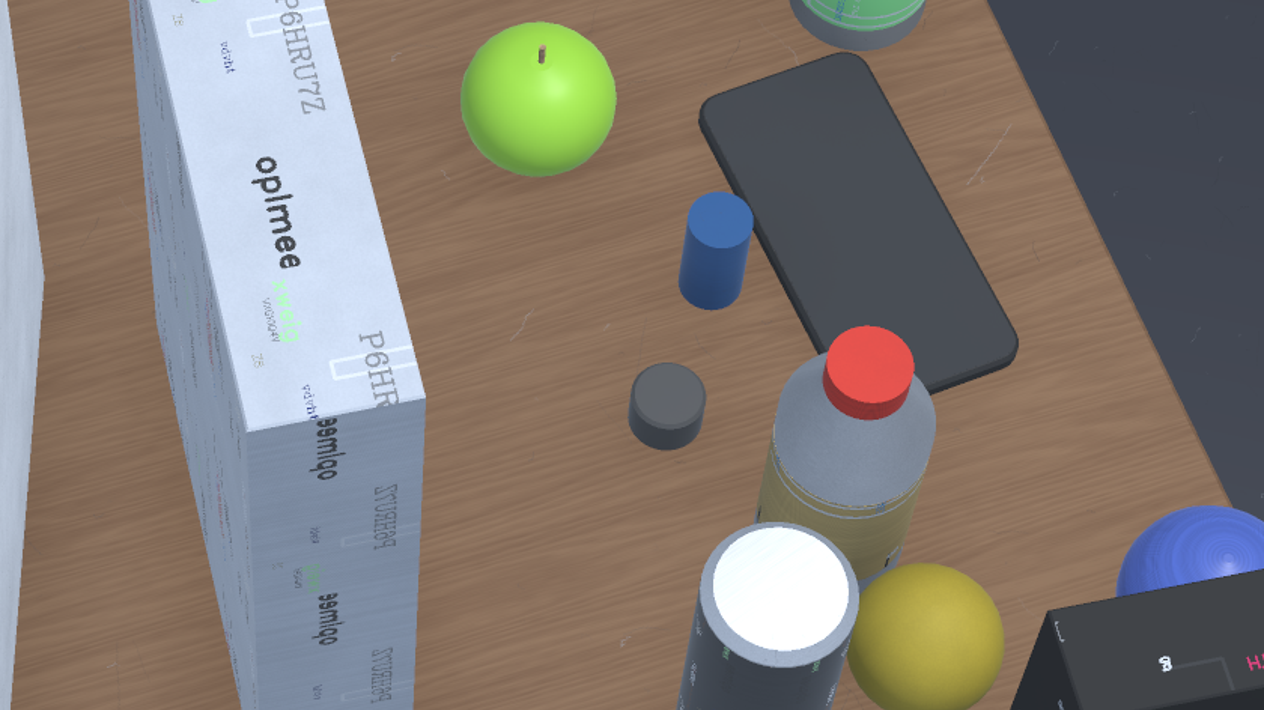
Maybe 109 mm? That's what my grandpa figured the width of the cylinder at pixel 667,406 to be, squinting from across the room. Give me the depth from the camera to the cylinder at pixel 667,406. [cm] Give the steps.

Actual span ~ 2.8 cm
Edges: (629, 401), (704, 411)
Apparent span = sqrt((704 - 629)**2 + (411 - 401)**2) = 76 px
Focal length ~ 3920 px
Distance = focal length * actual span / apparent span = 3920 * 2.8 / 76 = 144.4 cm
